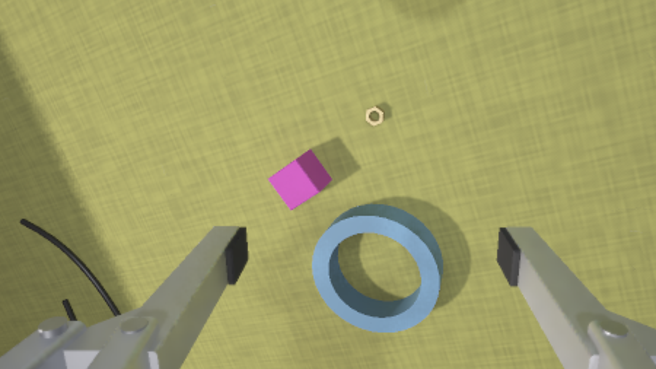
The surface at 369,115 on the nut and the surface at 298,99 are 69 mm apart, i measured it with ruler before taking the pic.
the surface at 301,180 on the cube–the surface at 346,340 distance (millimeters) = 193
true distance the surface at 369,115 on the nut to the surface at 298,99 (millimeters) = 69
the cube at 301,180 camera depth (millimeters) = 414
